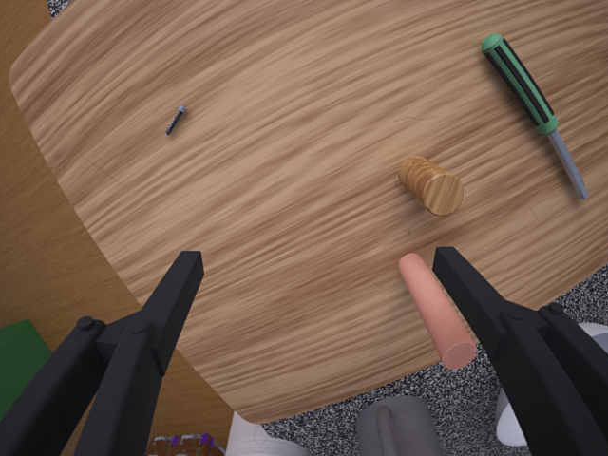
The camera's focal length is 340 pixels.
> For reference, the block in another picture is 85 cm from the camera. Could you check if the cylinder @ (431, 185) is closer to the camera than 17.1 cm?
yes
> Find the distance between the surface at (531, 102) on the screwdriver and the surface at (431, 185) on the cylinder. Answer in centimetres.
9.2 cm
